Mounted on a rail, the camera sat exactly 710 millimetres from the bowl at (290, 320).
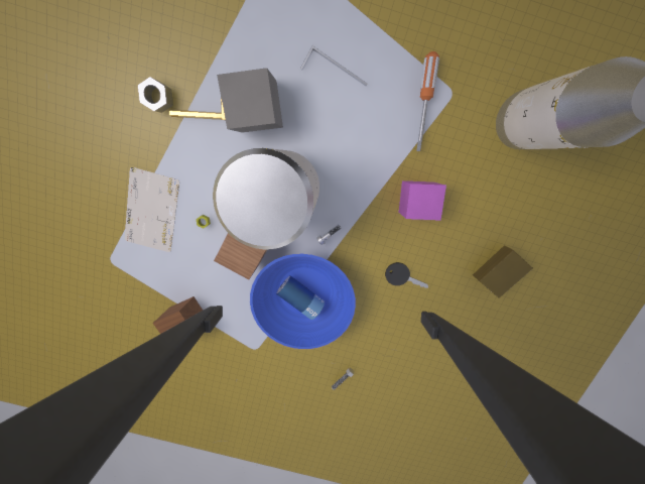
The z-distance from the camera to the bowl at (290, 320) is 710 millimetres.
